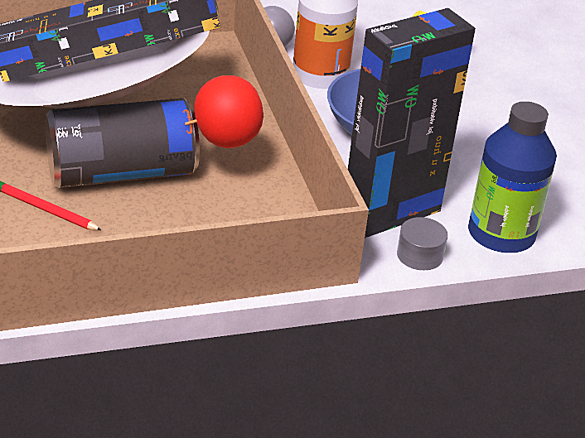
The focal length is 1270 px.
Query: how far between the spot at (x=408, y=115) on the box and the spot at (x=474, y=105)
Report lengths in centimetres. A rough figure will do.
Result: Approximately 25 centimetres.
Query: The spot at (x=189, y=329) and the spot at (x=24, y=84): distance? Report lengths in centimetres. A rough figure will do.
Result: Approximately 29 centimetres.
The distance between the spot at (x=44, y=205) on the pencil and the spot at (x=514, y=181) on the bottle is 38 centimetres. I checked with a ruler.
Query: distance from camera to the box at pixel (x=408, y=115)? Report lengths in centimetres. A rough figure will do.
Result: Approximately 99 centimetres.
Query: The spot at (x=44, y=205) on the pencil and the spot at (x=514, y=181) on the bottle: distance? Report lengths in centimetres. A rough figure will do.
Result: 38 centimetres.
